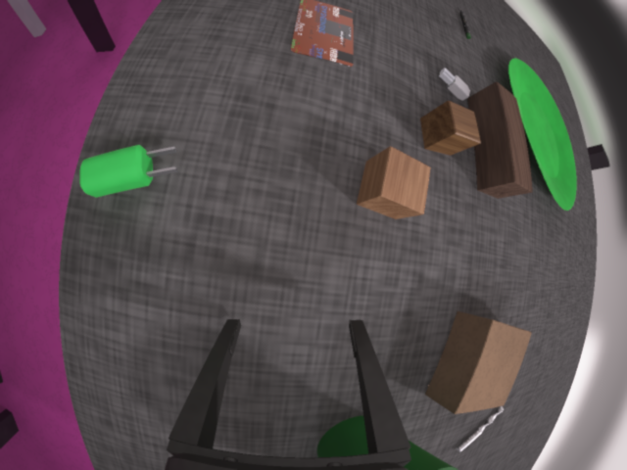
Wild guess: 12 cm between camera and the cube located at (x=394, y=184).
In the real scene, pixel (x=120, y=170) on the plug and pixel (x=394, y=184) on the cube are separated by 15.9 cm, point to point.
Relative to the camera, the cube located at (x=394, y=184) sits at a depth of 14.5 cm.
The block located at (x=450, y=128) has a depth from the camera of 16.3 cm.
